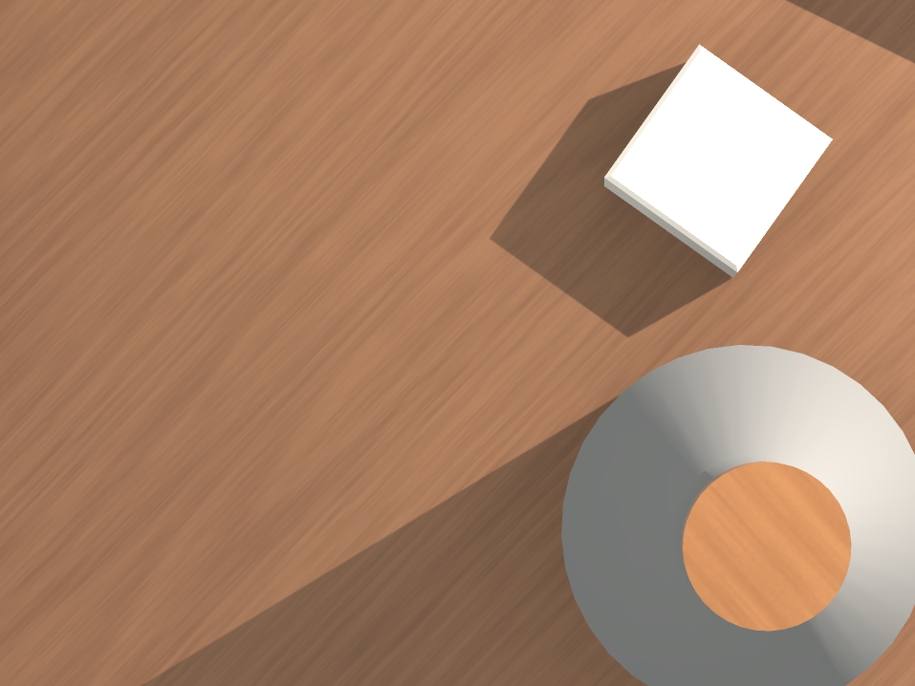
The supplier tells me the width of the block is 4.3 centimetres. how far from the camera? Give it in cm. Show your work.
True size = 4.3 cm, as given
Edges: (649, 113), (782, 208)
Size in the image = √((782 − 649)² + (208 − 113)²) = 163 px
Focal length ≈ 4150 px
Distance from the camera = focal length × true size / size in the image = 4150 × 4.3 / 163 = 109.5 cm
